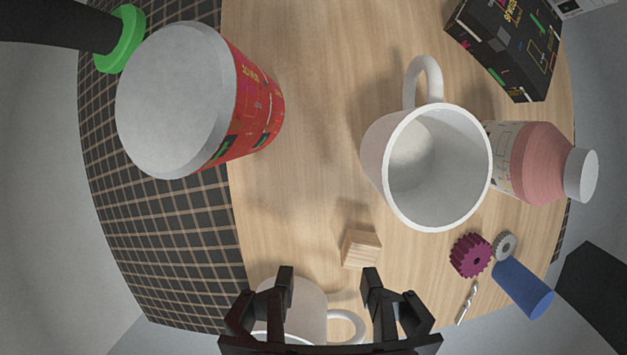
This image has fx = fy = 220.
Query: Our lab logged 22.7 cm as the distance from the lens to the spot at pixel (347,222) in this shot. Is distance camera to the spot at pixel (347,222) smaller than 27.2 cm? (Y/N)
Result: Y.
